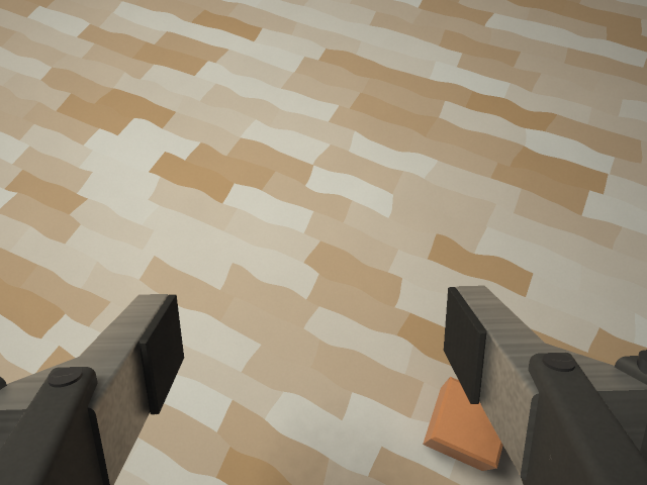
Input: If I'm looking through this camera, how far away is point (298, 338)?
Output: 21.6 cm
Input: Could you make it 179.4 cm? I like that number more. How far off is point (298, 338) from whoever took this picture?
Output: 21.6 cm
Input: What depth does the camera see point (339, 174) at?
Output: 25.6 cm
